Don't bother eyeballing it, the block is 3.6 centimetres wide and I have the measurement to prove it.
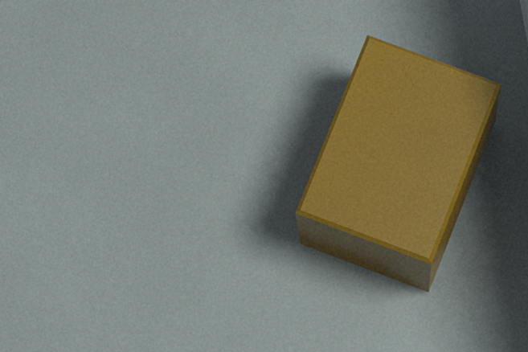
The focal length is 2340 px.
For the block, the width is 3.6 centimetres.
